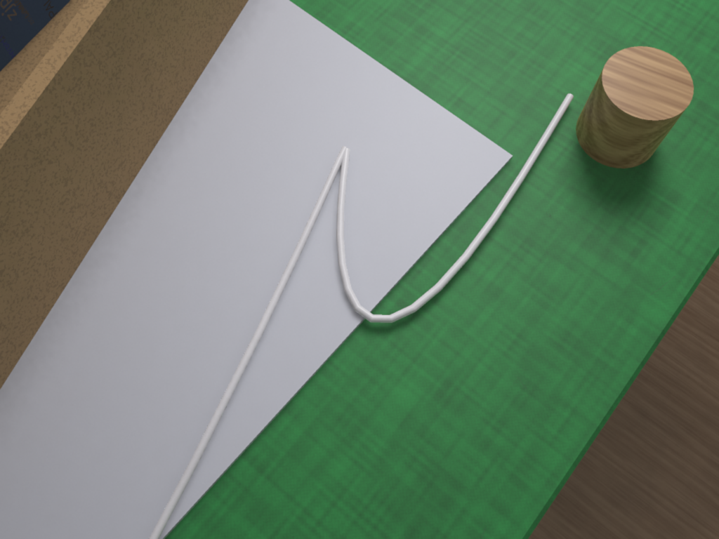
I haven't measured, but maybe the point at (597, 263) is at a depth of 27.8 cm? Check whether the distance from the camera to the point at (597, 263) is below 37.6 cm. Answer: yep
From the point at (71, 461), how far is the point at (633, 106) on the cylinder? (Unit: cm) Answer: approximately 25 cm
